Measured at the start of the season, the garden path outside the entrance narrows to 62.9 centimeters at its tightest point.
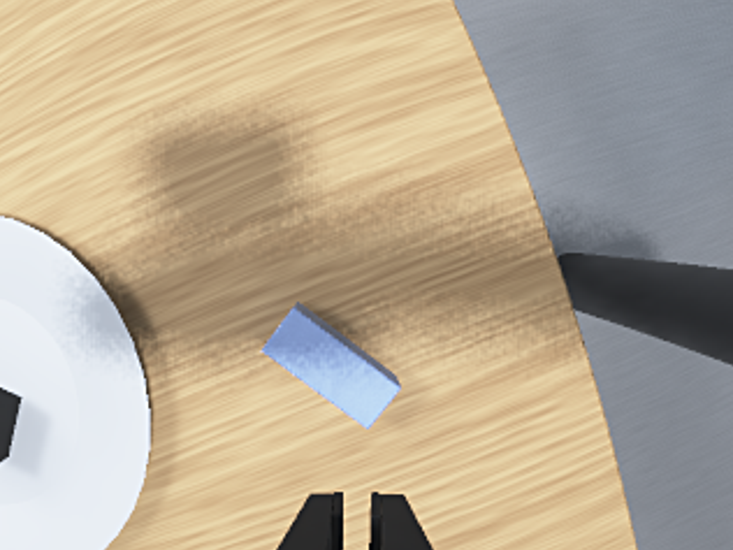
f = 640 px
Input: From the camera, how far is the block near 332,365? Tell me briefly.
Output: 35.4 centimeters, roughly.
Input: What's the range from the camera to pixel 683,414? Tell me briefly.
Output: It's roughly 104.2 centimeters from the lens.
